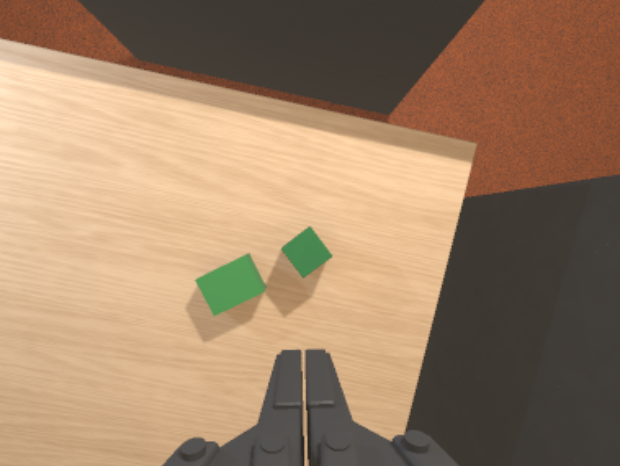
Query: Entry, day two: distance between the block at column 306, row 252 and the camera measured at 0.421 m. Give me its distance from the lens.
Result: 0.421 m
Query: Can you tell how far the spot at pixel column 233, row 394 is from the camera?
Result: 0.472 m
